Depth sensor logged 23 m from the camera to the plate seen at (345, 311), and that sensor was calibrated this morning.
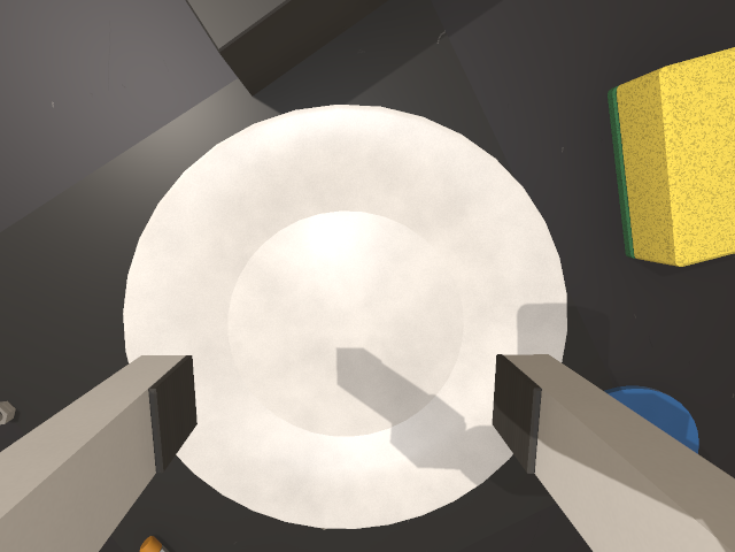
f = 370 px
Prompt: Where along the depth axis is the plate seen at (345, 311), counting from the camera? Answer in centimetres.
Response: Roughly 23.3 centimeters. The 23 m figure must have the wrong number or unit.

